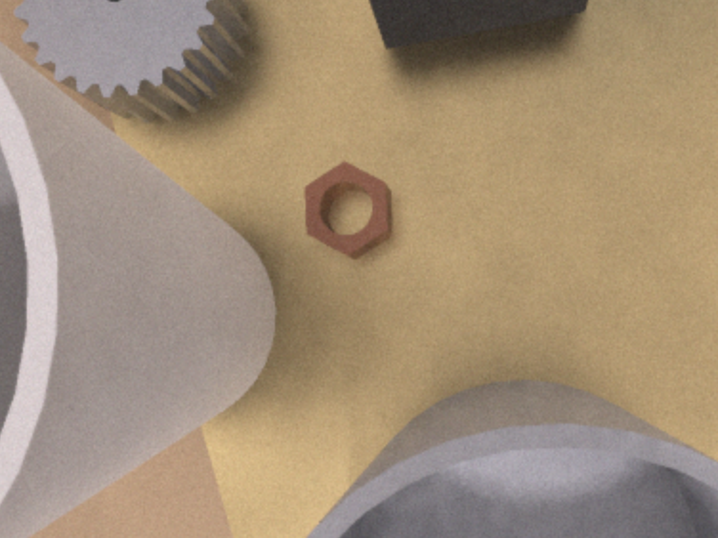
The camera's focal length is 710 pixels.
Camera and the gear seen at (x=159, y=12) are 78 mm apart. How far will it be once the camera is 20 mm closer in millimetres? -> 58 mm
